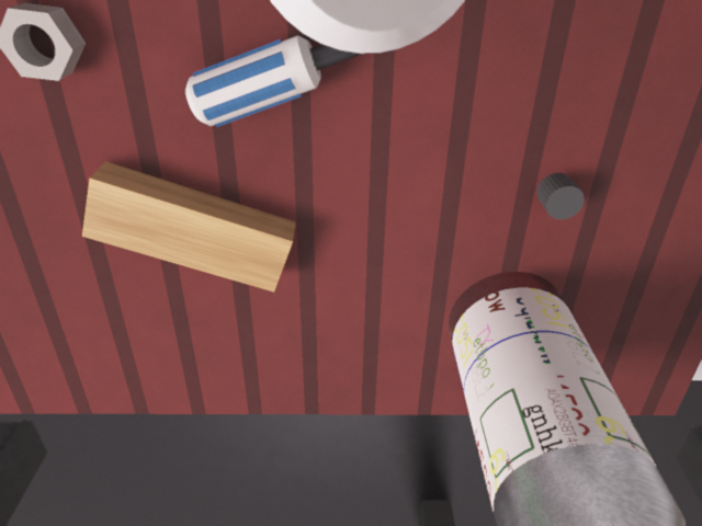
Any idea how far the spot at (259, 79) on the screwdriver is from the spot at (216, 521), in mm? 2141 mm
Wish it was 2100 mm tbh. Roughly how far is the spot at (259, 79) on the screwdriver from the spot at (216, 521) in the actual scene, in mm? 2141 mm
